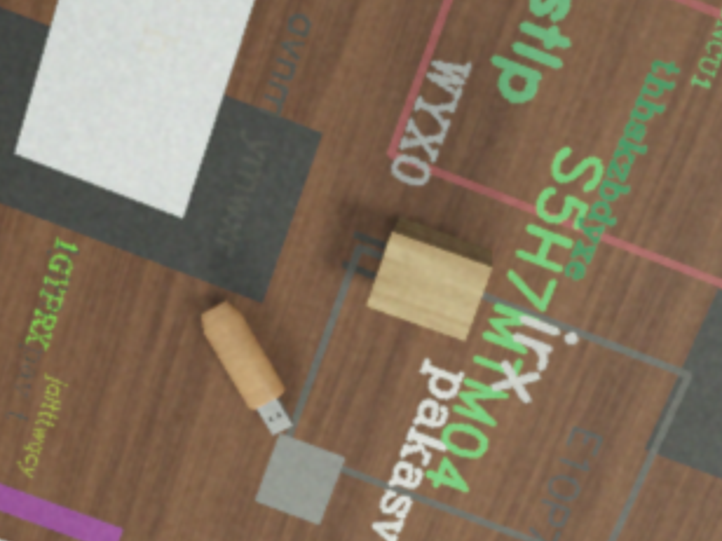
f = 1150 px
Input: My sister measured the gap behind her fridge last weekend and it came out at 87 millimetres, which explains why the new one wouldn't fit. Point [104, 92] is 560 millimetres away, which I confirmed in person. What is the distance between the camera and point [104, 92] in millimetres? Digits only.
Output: 560
